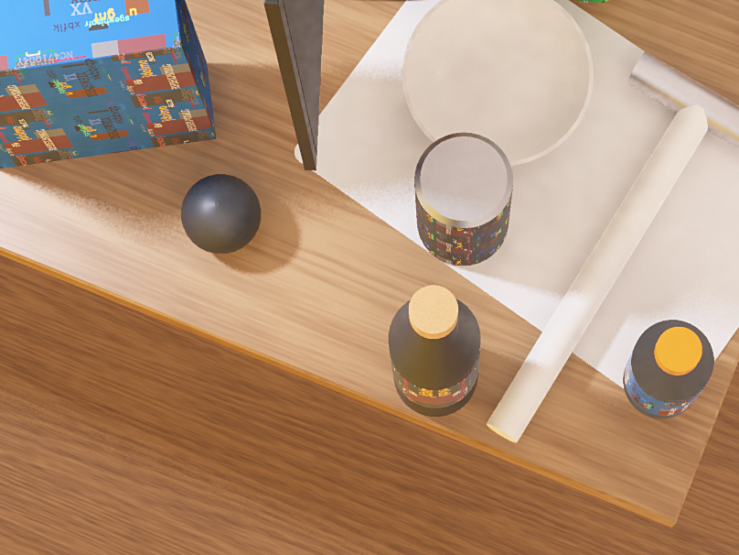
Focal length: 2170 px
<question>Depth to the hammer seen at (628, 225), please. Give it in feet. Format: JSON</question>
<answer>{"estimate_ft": 5}</answer>
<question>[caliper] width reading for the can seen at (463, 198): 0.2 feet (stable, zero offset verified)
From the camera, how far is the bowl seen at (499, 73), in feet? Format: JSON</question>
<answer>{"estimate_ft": 5}</answer>
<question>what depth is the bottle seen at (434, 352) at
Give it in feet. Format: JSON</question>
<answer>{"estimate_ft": 4.3}</answer>
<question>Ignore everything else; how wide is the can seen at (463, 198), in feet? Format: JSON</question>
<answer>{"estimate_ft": 0.2}</answer>
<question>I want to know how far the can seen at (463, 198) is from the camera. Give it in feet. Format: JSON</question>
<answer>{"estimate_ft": 4.6}</answer>
